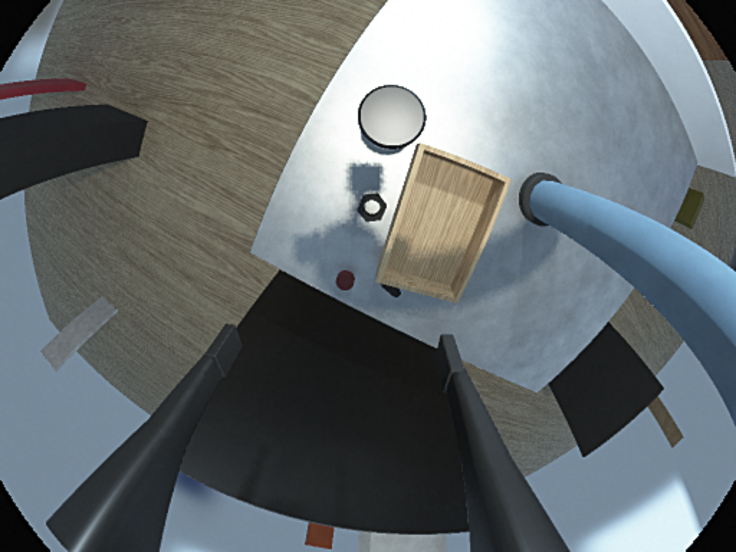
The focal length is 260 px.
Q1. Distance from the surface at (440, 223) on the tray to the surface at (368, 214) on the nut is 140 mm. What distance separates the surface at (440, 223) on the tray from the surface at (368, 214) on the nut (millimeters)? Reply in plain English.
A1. Straight line: 140 mm.

